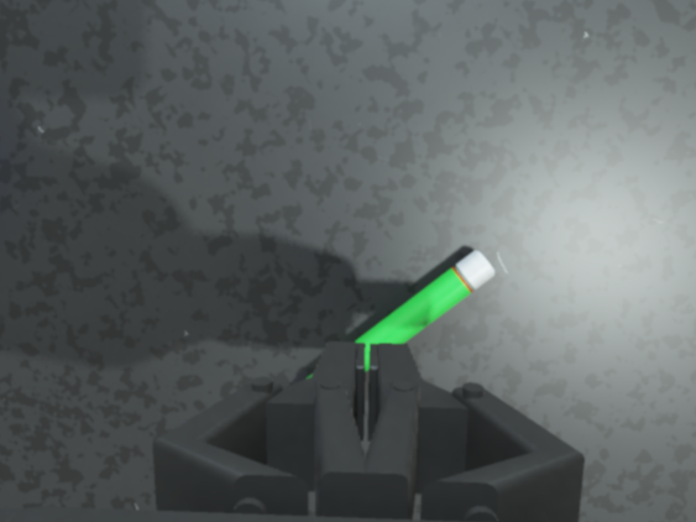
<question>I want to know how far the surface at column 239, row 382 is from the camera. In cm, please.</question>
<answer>19</answer>
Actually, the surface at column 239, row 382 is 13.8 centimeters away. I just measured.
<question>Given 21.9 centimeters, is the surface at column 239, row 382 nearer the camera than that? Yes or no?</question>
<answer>Yes</answer>
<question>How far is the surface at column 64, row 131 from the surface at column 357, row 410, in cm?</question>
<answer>10</answer>
